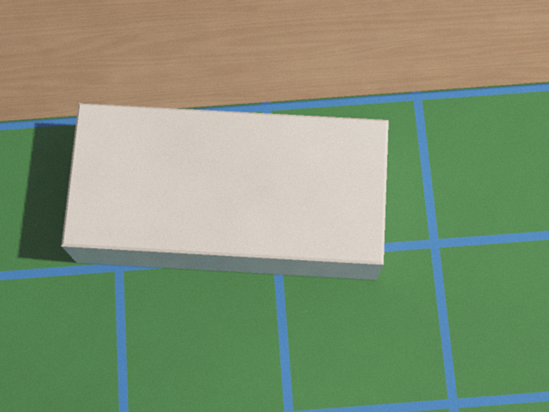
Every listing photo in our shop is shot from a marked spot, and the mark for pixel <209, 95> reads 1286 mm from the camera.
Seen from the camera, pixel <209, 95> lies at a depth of 1286 mm.
